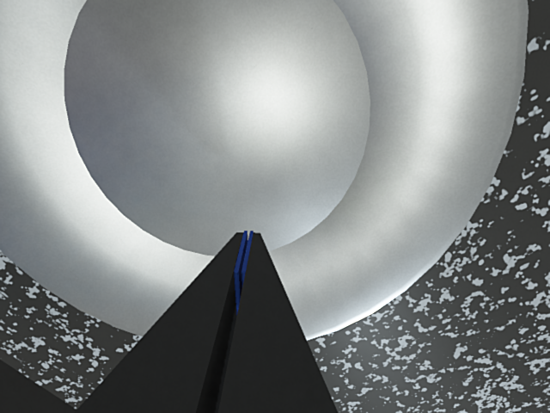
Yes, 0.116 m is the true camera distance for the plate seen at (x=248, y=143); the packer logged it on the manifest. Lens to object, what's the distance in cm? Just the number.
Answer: 11.6
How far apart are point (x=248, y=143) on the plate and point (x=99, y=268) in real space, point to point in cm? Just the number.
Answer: 9.2
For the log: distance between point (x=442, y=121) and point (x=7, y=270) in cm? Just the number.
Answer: 21.9
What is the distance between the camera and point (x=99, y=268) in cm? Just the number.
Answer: 13
